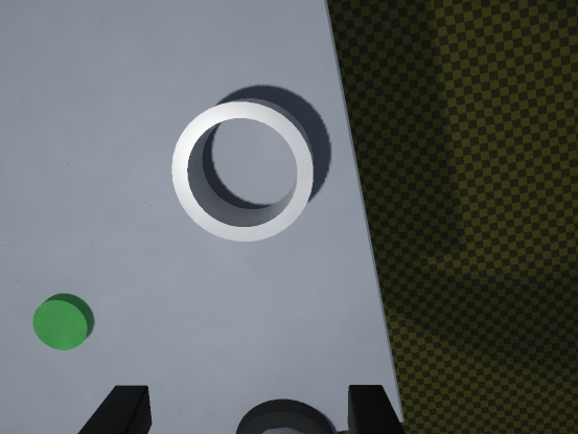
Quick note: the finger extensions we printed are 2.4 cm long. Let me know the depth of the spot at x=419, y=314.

131.5 cm

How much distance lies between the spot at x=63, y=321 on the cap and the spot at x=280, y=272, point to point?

18.7 cm

